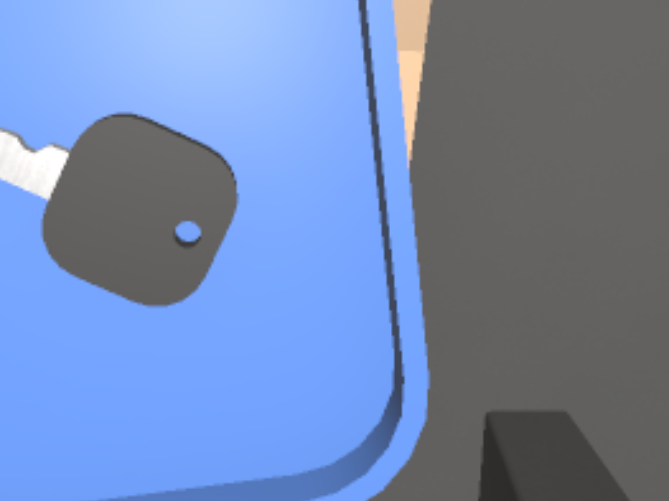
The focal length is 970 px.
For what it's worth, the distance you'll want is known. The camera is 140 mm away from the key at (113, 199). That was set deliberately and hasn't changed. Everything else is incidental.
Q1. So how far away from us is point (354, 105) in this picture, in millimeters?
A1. The camera is 144 mm from point (354, 105).

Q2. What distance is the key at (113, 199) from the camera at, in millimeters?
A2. From what you told me, 140 mm.

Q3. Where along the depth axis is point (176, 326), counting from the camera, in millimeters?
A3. 150 mm.

